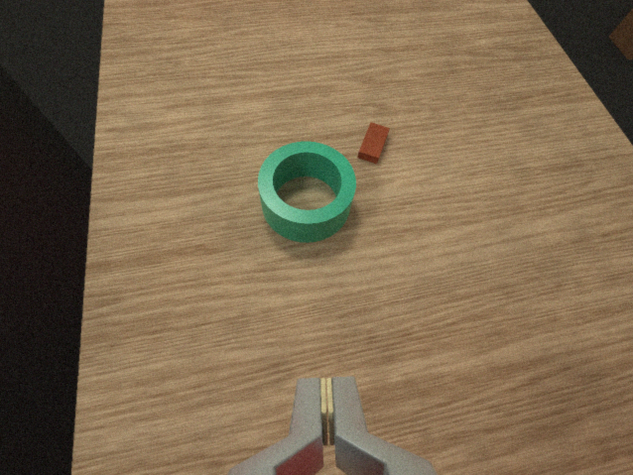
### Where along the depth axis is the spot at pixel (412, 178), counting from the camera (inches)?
17.9

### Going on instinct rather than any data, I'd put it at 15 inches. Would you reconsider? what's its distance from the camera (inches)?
17.9

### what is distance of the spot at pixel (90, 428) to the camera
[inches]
12.5

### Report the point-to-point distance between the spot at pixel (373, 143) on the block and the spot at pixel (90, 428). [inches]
16.9

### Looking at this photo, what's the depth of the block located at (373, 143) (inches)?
18

